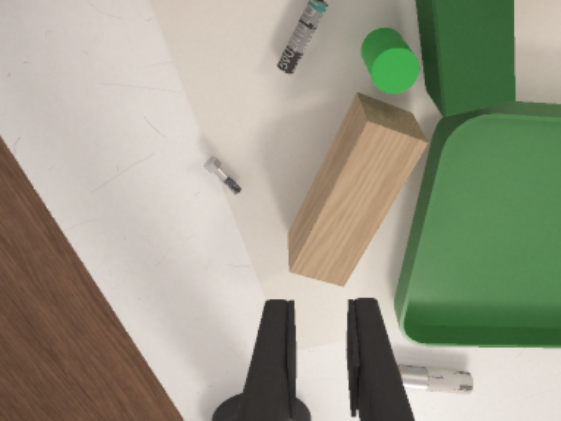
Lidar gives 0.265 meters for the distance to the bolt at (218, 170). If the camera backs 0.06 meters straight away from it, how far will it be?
0.325 meters

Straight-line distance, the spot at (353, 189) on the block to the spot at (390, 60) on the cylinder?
0.062 meters

